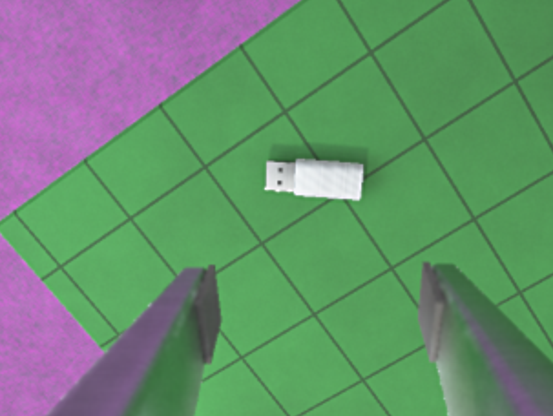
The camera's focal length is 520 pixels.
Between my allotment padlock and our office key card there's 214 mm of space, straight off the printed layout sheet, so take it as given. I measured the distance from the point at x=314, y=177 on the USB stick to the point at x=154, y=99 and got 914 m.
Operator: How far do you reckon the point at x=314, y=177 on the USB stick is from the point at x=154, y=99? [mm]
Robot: It looks closer to 914 mm, so I'd double-check that 914 m.
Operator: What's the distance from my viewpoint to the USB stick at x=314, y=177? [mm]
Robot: 210 mm
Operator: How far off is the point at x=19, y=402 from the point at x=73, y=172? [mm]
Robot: 1294 mm
